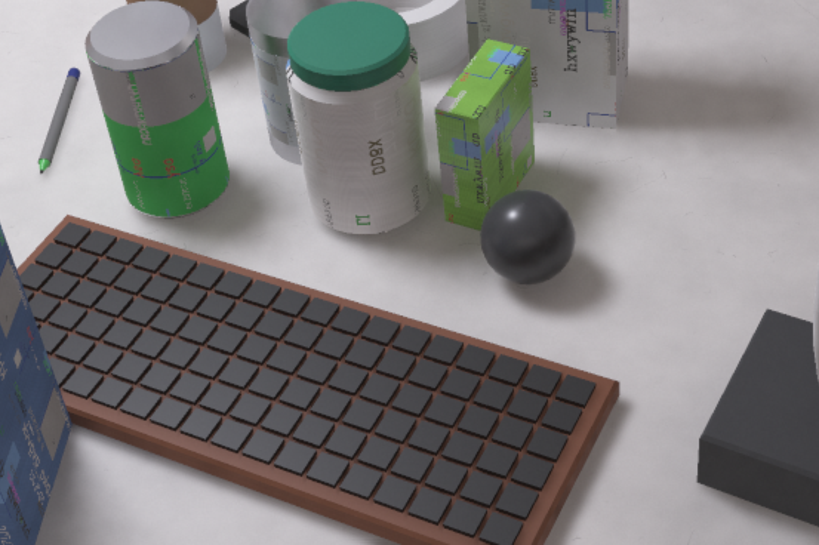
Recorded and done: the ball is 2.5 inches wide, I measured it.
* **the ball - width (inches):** 2.5
